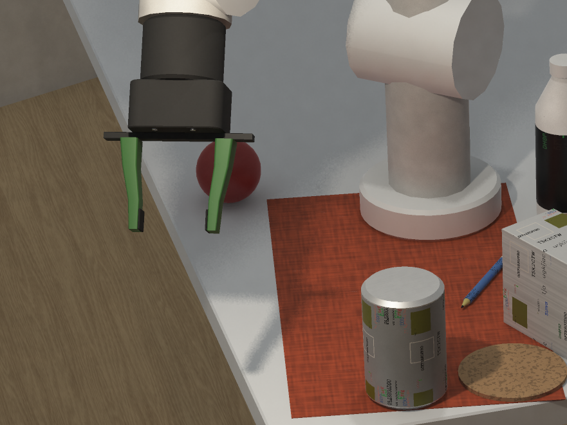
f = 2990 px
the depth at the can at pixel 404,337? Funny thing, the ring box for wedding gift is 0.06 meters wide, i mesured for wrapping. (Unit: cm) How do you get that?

Actual span ≈ 12.7 cm
Edge pixels: (402, 266), (406, 408)
Apparent span = √((406 - 402)² + (408 - 266)²) = 142 px
Depth = focal length · actual span / apparent span = 2990 · 12.7 / 142 = 267.4 cm
